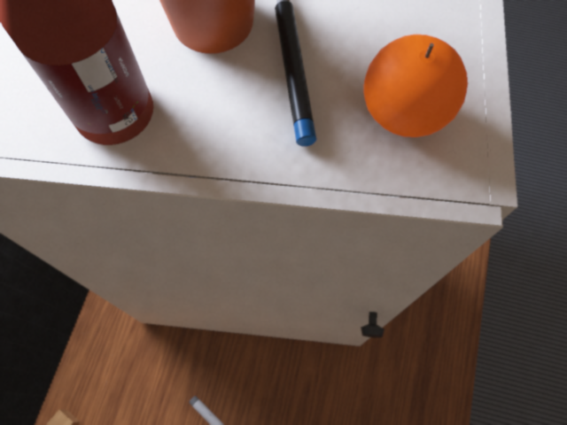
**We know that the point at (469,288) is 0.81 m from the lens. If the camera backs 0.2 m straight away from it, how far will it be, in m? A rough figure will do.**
1.01 m.

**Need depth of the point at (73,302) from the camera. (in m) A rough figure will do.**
1.17 m.

